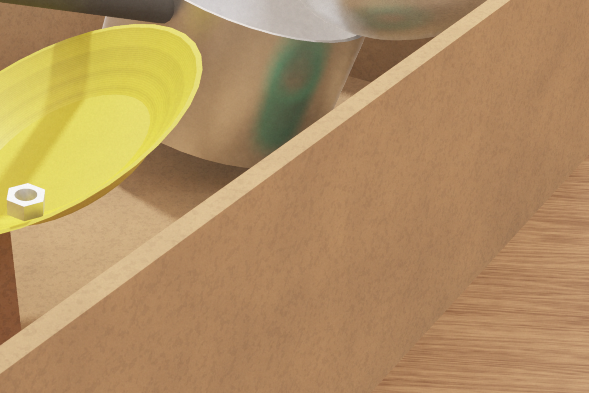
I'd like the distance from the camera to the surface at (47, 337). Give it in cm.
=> 38.9 cm
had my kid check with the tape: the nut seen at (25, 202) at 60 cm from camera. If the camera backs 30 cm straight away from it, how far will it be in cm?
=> 90 cm
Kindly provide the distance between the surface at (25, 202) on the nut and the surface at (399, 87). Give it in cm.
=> 18.9 cm
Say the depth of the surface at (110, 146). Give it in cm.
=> 66.7 cm
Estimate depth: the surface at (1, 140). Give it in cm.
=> 71.4 cm
